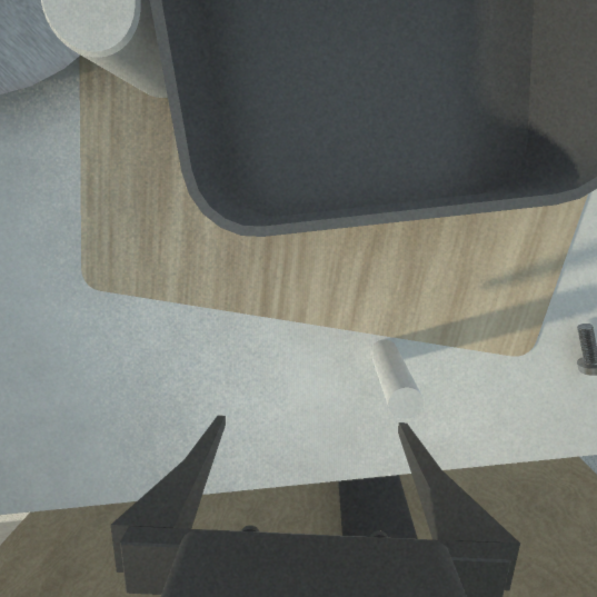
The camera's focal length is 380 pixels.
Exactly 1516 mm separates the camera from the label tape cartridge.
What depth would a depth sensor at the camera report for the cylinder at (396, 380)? roughly 190 mm
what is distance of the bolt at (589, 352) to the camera roughly 227 mm
